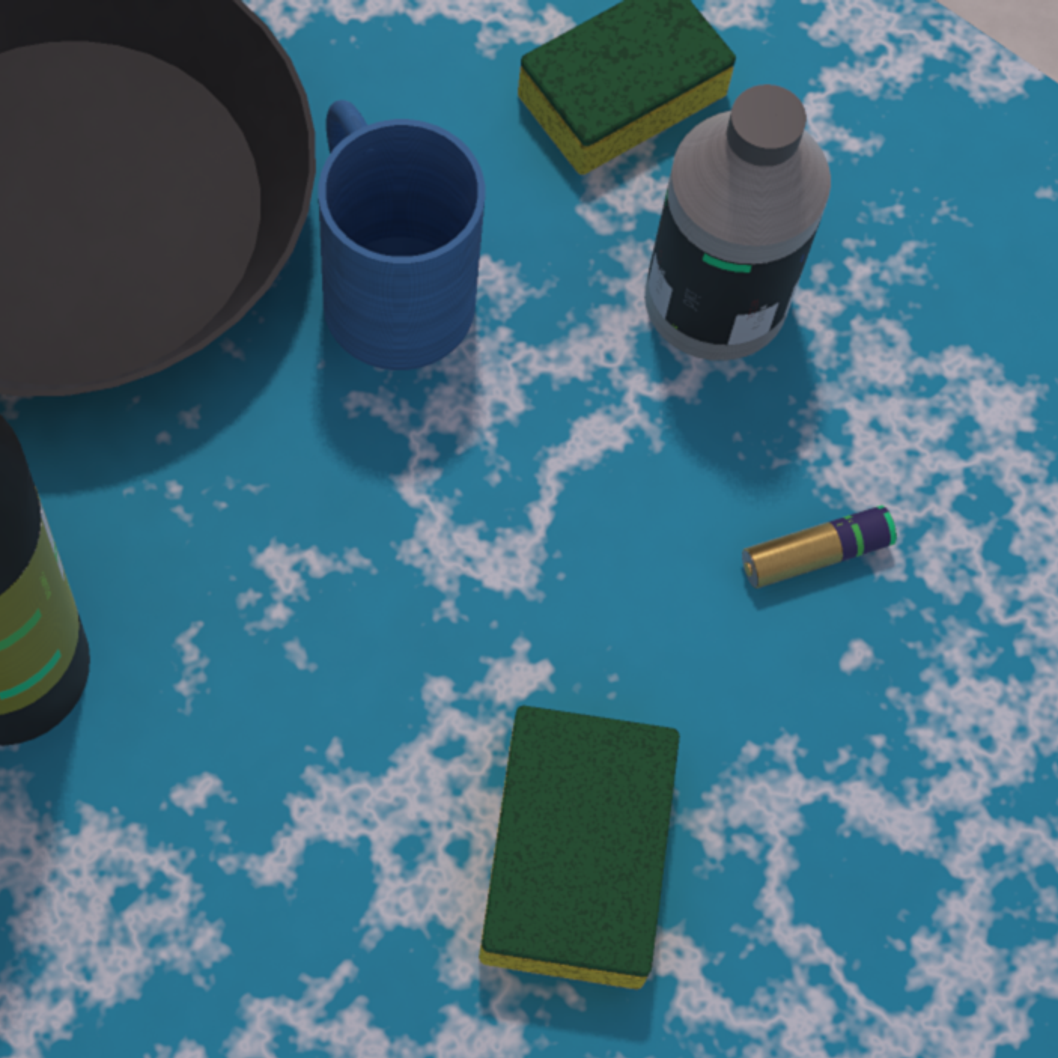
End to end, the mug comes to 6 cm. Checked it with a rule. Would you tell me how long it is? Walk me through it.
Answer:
Actual size ≈ 6.0 cm, as given
There's nothing to calculate: the length is 6.0 cm.
